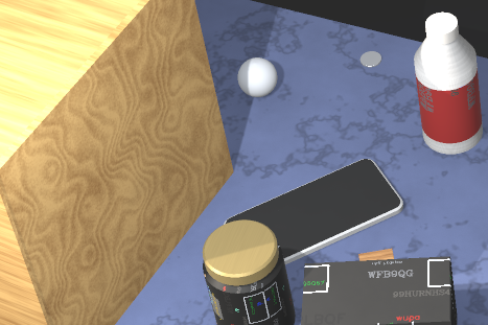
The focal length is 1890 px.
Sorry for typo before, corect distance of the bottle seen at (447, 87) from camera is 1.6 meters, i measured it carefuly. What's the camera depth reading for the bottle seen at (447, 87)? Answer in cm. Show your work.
Distance ≈ 160.0 cm, as given
There's nothing to calculate: the depth is 160.0 cm.
